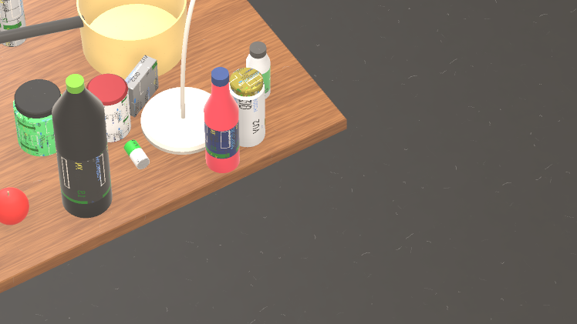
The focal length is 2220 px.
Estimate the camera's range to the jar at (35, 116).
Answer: 12.7 ft
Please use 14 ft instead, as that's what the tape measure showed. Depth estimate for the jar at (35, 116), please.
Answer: 14 ft
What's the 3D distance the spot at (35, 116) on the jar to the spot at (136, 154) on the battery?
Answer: 0.7 ft
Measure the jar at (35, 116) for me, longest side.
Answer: 0.5 ft
